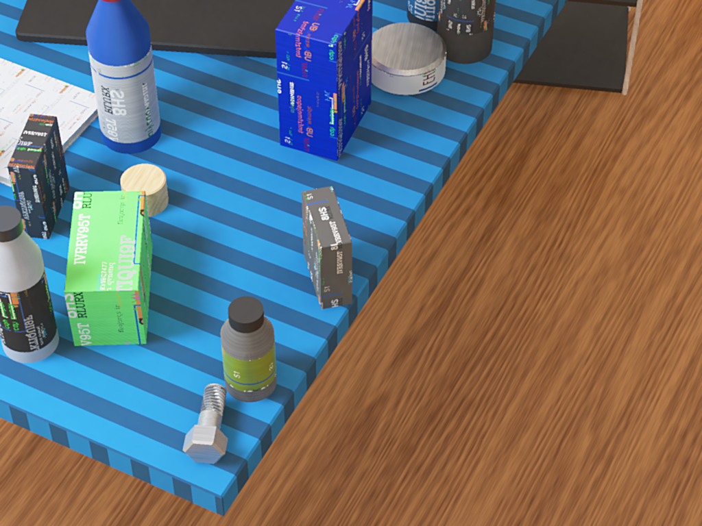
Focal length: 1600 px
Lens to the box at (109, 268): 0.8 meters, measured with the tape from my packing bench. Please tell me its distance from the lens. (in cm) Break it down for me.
Distance from the camera ~ 80.0 cm (your figure)
There's nothing to calculate: the depth is 80.0 cm.
